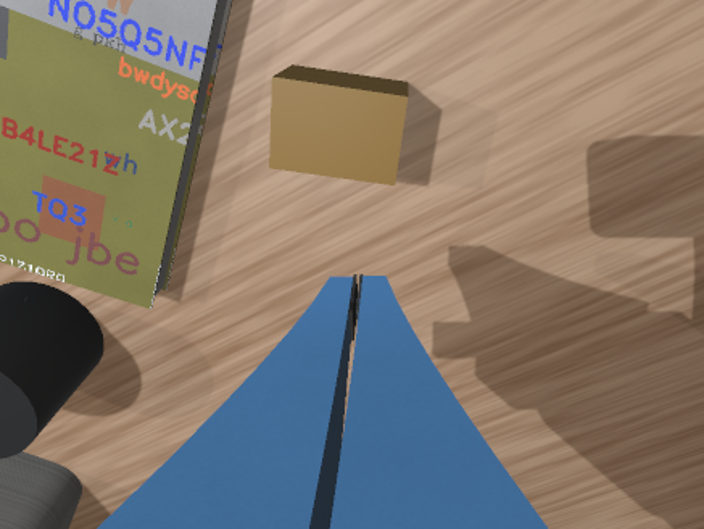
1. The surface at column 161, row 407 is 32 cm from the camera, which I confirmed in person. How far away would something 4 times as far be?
Going by the figure you gave, it's 128 cm.
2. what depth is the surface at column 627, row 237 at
The depth is 23.2 cm.
